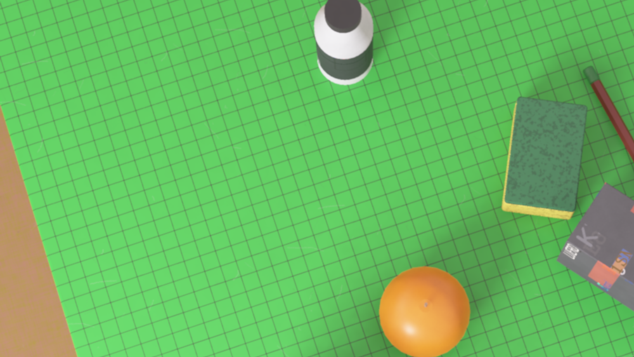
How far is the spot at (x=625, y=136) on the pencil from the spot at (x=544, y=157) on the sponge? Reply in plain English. Just about 8 centimetres.
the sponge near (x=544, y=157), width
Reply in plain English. 6 centimetres or so.
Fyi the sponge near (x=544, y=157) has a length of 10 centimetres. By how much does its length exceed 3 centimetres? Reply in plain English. That would be 7 centimetres.
